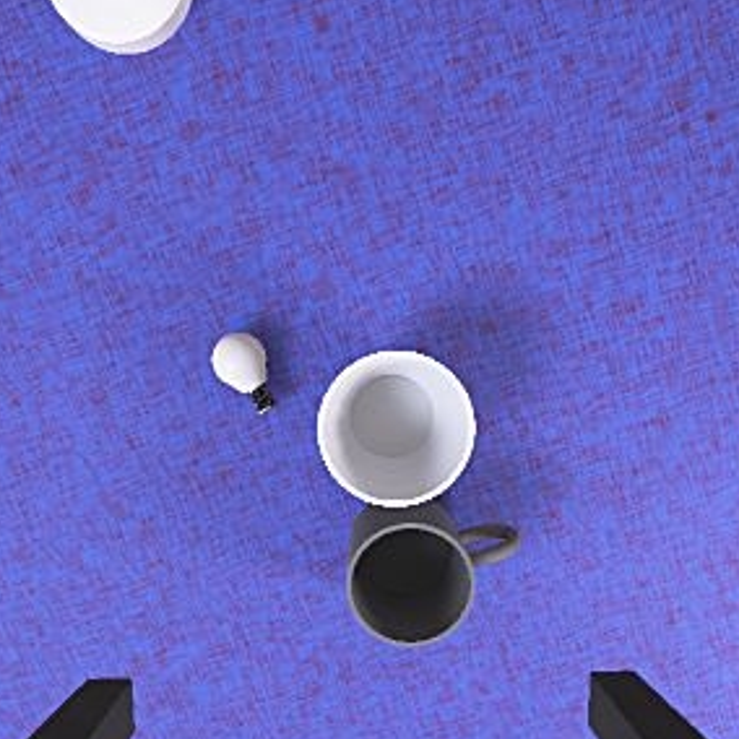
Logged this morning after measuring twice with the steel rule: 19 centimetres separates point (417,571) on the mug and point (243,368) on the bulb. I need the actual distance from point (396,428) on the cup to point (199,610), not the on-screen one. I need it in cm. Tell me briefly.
Straight line: 19.9 centimetres.
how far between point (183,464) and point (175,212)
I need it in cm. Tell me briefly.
I get 17.3 centimetres.
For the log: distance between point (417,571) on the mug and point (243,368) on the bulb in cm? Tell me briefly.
Using the given value, 19 centimetres.
